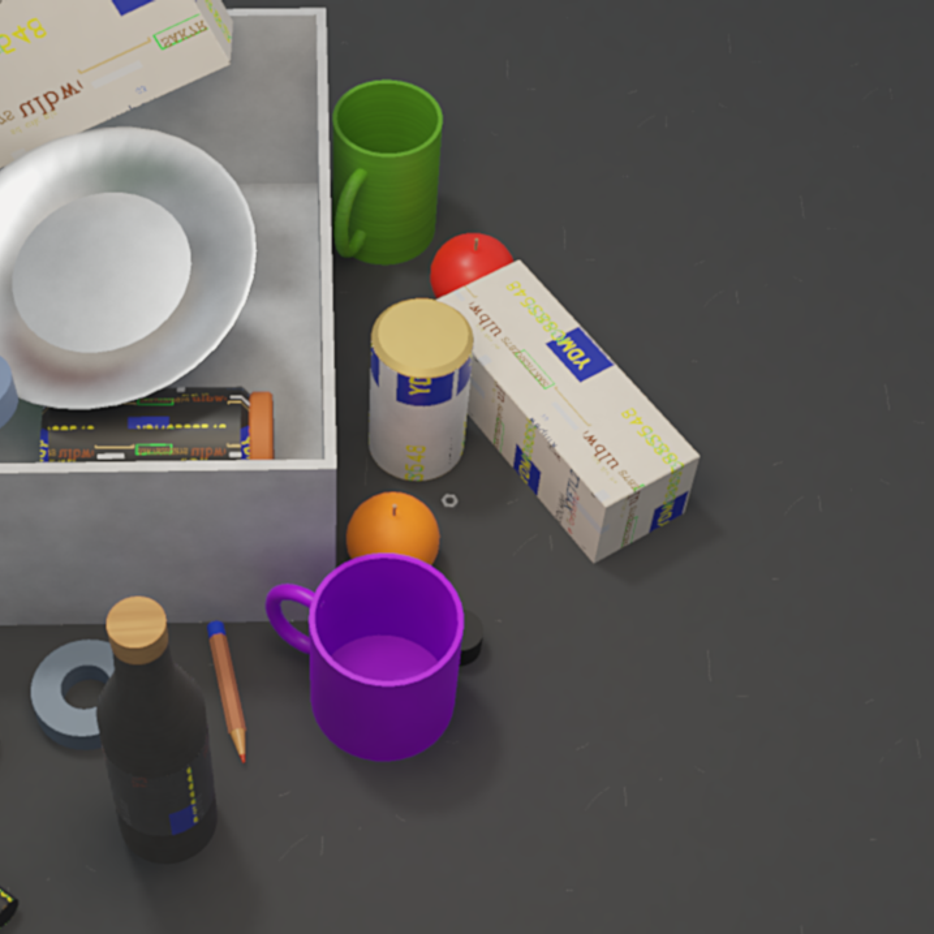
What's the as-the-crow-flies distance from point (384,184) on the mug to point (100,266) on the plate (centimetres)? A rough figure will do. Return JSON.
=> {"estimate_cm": 23}
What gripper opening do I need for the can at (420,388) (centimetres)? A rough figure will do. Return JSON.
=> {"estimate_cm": 6}
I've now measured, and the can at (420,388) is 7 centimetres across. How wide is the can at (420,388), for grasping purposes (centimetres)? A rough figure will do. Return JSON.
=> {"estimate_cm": 7}
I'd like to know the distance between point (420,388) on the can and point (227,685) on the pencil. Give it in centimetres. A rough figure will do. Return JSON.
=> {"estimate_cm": 25}
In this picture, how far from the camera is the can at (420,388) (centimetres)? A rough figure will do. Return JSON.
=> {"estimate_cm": 129}
